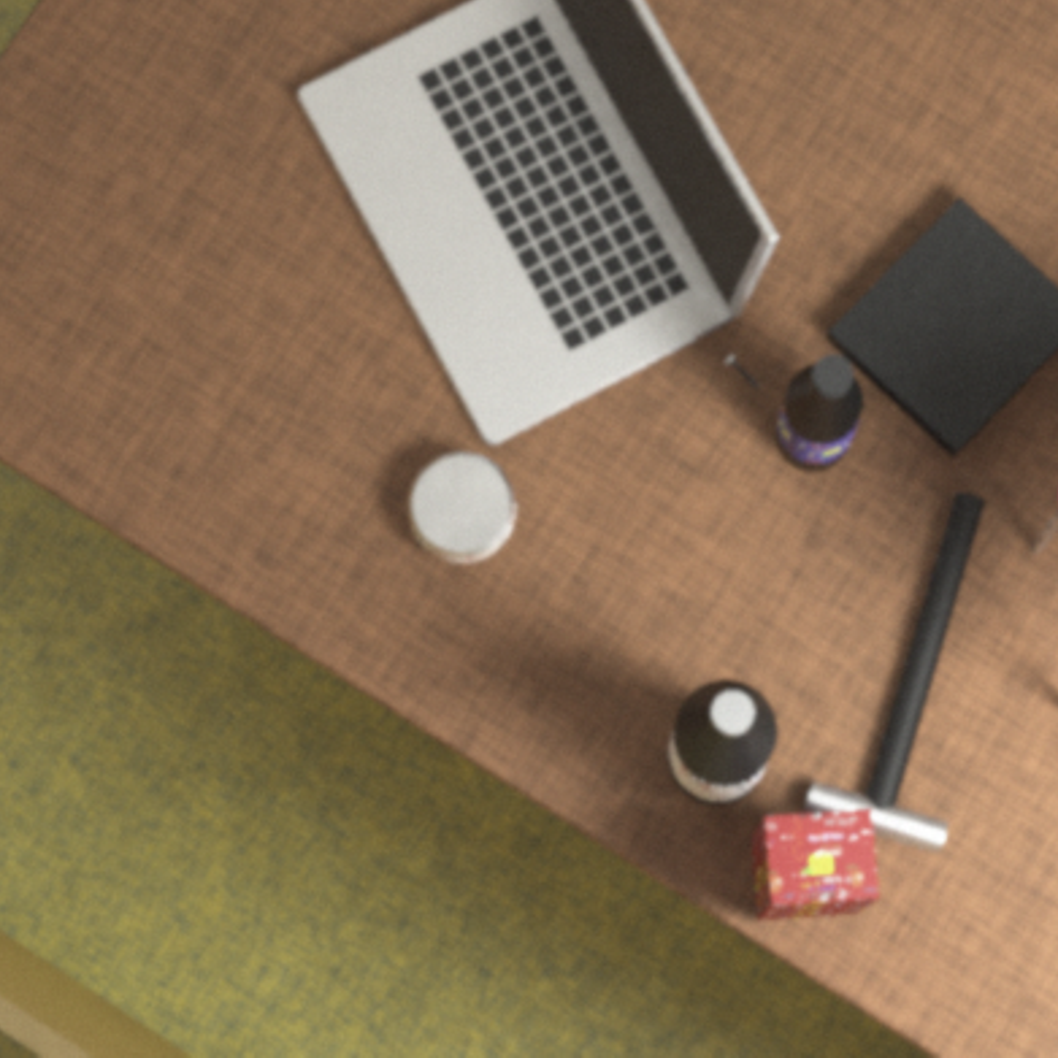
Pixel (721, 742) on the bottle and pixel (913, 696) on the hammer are 0.9ft apart.
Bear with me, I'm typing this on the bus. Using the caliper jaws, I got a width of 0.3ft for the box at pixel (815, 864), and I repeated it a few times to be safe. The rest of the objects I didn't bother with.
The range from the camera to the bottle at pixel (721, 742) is 8.3ft.
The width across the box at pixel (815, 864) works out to 0.3ft.
